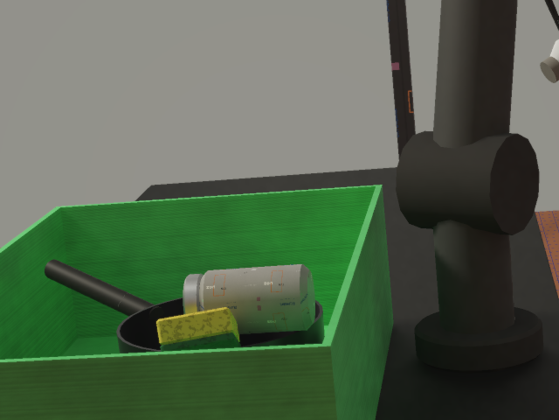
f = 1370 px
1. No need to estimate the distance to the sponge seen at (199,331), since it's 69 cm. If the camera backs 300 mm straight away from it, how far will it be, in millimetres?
That comes to 990 mm.
